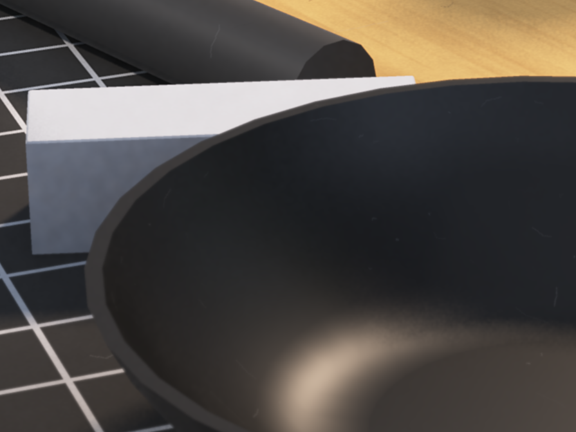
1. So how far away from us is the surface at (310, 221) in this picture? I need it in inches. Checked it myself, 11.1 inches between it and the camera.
11.1 inches.
